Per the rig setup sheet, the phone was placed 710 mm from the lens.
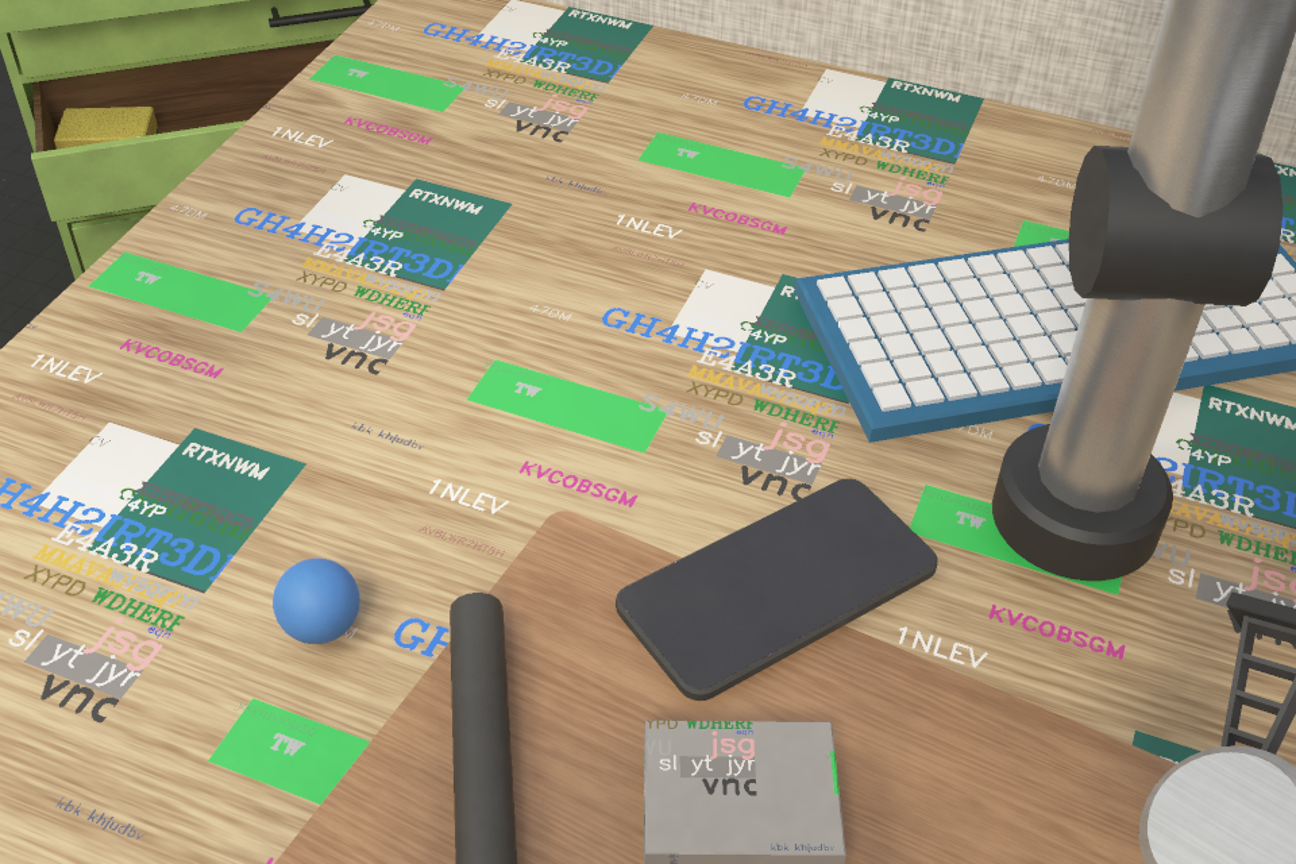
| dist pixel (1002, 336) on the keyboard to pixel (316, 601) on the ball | 404 mm |
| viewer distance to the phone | 710 mm |
